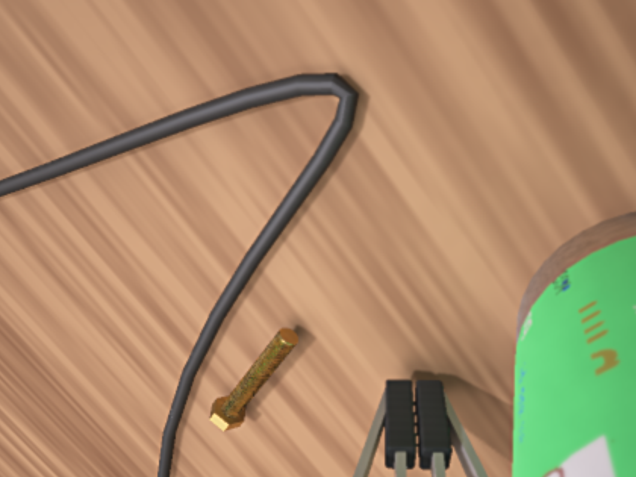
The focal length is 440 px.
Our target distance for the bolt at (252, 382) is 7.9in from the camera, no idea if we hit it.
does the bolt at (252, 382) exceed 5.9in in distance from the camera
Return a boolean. false
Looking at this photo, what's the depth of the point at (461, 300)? The depth at the point at (461, 300) is 3.8in.
